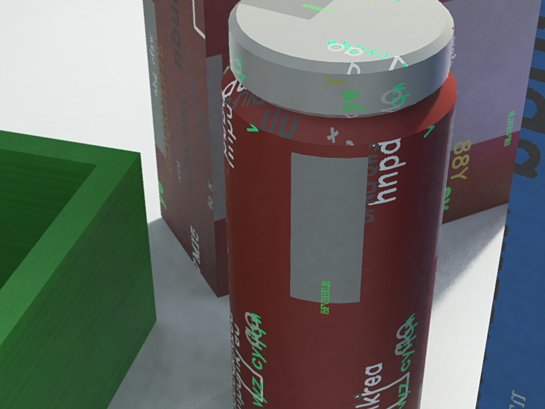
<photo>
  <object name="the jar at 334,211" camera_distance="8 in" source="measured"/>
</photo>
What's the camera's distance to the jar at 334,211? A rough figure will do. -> 8 in
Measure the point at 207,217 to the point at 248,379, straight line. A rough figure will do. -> around 3 in
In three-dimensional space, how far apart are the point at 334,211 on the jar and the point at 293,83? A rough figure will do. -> around 1 in
